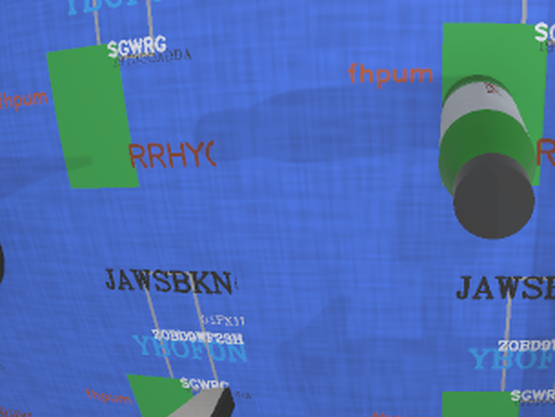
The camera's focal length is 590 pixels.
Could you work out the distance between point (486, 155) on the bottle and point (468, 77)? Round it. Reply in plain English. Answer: The direct distance between point (486, 155) on the bottle and point (468, 77) works out to 0.12 m.
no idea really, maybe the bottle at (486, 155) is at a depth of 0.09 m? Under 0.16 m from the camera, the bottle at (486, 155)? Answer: nope
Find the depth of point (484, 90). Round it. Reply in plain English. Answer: The camera is separated from point (484, 90) by 0.28 m.
